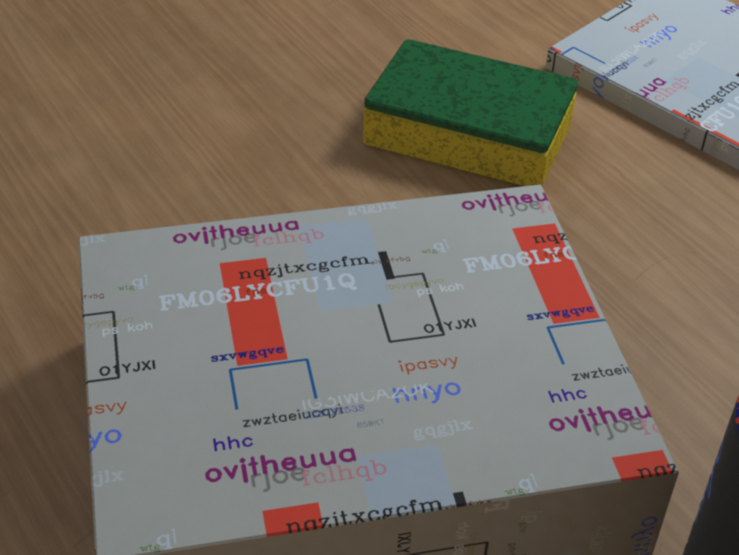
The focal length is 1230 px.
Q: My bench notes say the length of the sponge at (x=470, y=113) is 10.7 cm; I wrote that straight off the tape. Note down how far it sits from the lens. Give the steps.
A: True size = 10.7 cm (given)
Opposite edges: (370, 89), (565, 136)
Size in the image = √((565 − 370)² + (136 − 89)²) = 201 px
Distance = focal length × true size / size in the image = 1230 × 10.7 / 201 = 65.5 cm
